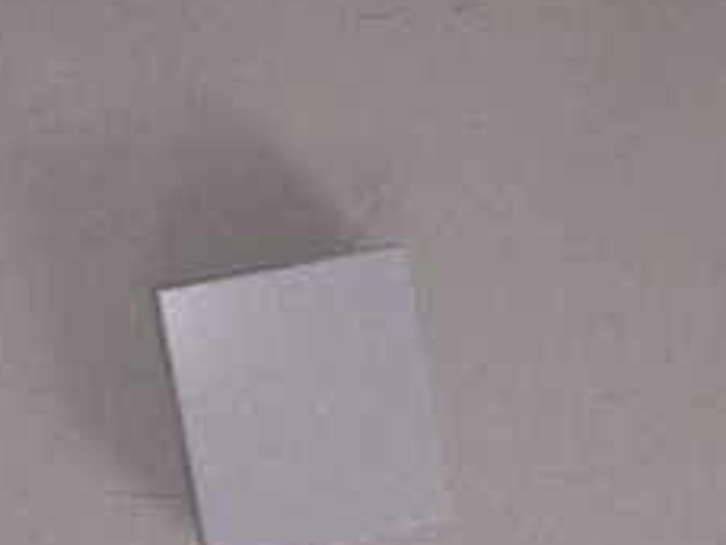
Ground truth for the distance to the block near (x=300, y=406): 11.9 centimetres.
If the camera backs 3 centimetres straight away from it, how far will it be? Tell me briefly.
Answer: It works out to 14.9 centimetres.
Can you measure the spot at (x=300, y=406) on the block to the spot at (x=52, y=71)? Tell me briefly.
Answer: I get 6.9 centimetres.
